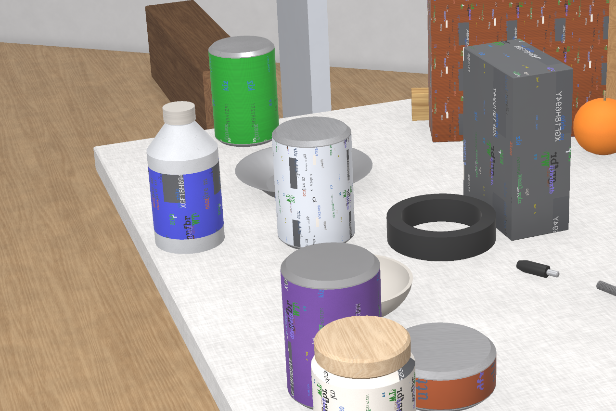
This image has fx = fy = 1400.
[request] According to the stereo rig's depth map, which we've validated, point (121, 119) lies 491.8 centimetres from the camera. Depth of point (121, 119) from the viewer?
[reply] 491.8 centimetres
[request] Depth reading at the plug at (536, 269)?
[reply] approx. 136.1 centimetres
